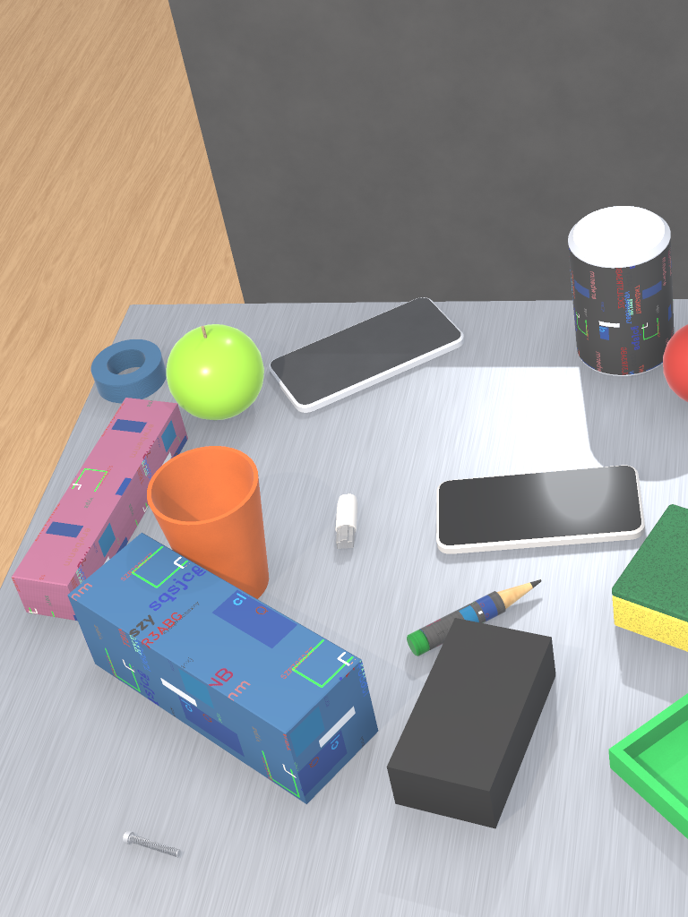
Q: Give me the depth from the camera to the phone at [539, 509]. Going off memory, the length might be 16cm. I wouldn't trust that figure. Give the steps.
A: Actual span: about 14.2 cm
Edges: (436, 518), (641, 501)
Span in the image = sqrt((641 - 436)^2 + (518 - 501)^2) = 206 px
Focal length: about 1640 px
Distance = focal length * actual span / span in the image = 1640 * 14.2 / 206 = 113.0 cm
